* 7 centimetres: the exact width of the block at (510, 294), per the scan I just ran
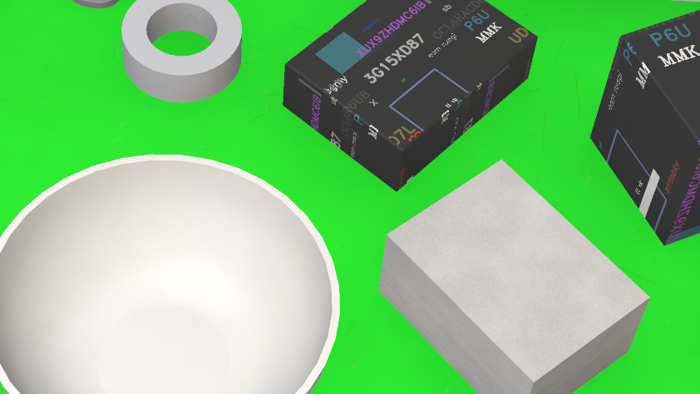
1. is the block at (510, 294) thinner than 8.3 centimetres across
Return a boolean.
True
